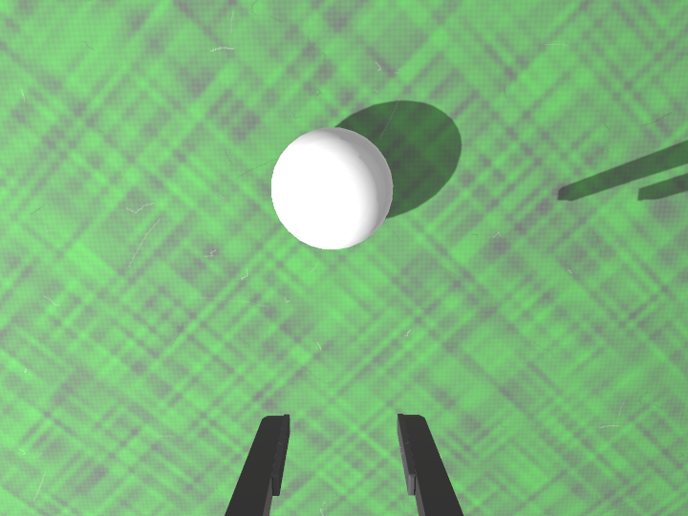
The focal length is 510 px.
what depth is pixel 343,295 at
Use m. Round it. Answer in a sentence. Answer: The depth of pixel 343,295 is 0.21 metres.
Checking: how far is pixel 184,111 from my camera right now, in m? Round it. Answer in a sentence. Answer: The distance from the camera to pixel 184,111 is 0.19 metres.
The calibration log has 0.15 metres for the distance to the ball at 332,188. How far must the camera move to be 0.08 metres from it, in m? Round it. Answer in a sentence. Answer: That comes to 0.07 metres.
